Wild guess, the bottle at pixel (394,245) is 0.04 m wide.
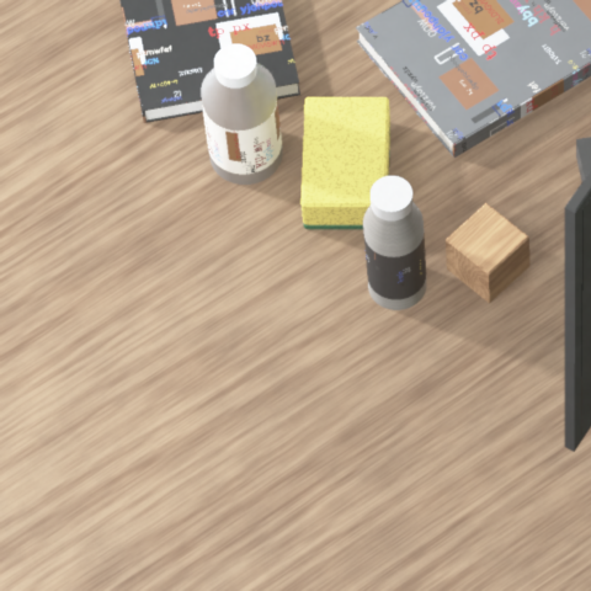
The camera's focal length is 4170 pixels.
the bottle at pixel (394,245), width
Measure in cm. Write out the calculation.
Depth ≈ 301.0 cm
Edges: (364, 245), (423, 240)
Apparent size = √((423 − 364)² + (245 − 240)²) = 59 px
Physical size = depth × apparent size ÷ focal length = 301.0 × 59 ÷ 4170 = 4.3 cm
